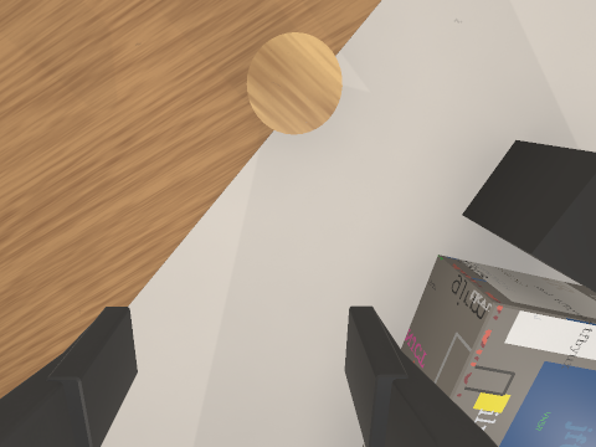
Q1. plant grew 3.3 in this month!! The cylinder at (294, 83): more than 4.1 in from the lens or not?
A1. yes

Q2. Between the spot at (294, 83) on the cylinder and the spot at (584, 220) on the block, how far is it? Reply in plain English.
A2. Measured in 3D, the distance from the spot at (584, 220) on the block to the spot at (294, 83) on the cylinder is 4.1 in.

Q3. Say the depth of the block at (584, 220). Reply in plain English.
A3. The camera is separated from the block at (584, 220) by 5 in.

